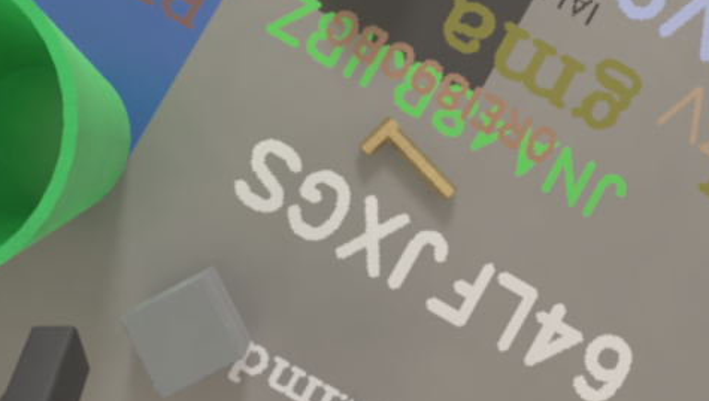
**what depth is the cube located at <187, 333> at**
approximately 24.3 centimetres

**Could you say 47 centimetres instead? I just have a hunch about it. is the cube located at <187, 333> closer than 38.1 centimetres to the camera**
yes

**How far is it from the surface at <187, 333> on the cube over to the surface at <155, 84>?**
approximately 8.4 centimetres

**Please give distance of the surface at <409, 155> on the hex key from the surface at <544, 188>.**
approximately 4.8 centimetres

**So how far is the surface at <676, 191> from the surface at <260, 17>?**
approximately 15.5 centimetres

